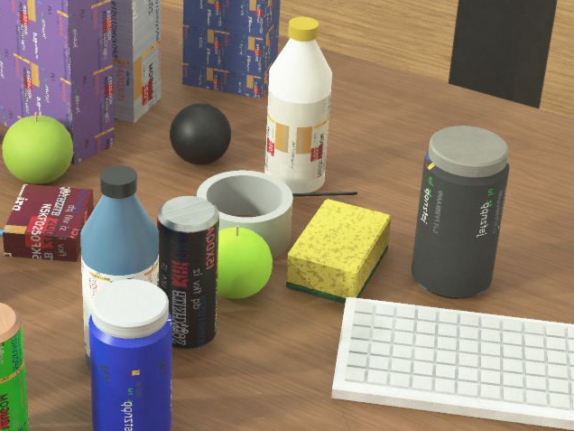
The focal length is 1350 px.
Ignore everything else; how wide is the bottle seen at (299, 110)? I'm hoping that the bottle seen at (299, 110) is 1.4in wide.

Something like 2.5in.

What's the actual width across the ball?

Roughly 2.5in.

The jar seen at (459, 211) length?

Roughly 6.4in at its longest.

